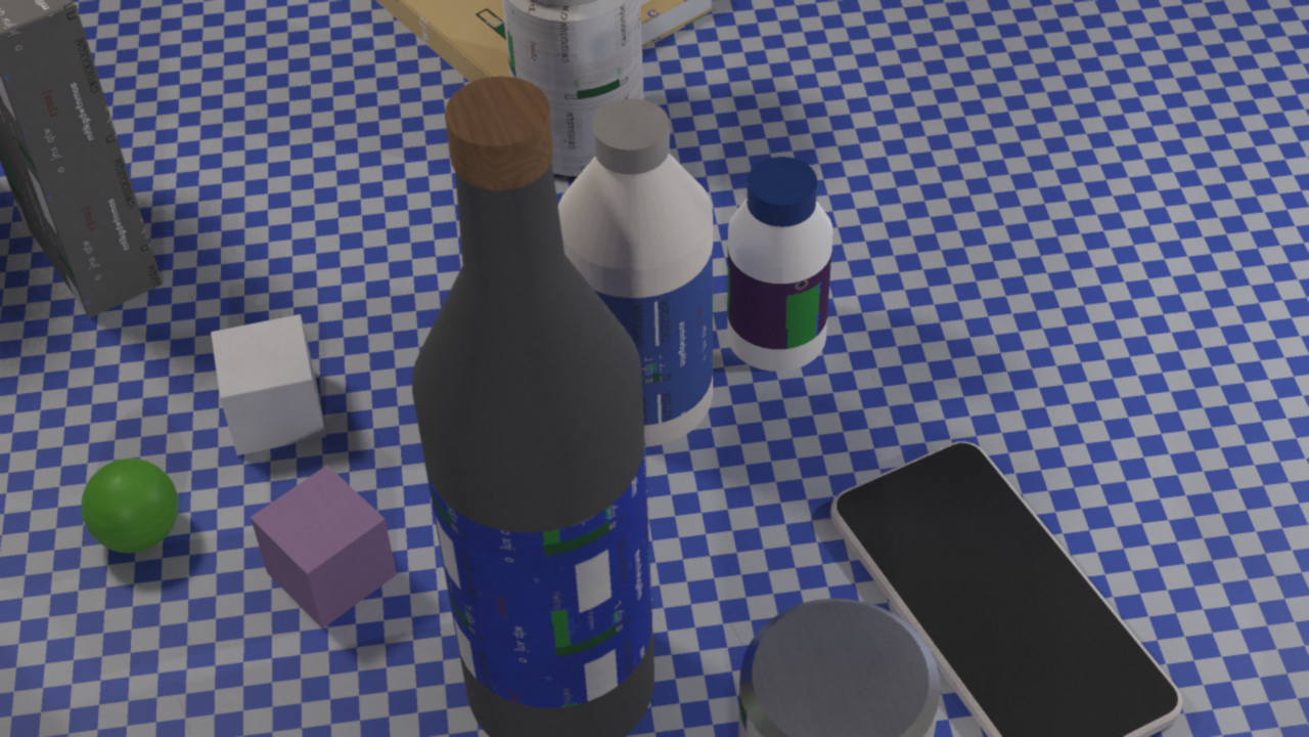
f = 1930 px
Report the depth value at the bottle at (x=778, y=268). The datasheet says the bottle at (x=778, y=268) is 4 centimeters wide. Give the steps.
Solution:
Actual size: about 4.0 cm, as given
Edges: (728, 262), (831, 265)
Size in pixels = sqrt((831 - 728)^2 + (265 - 262)^2) = 103 px
Distance from the camera = focal length * actual size / size in pixels = 1930 * 4.0 / 103 = 75.0 cm
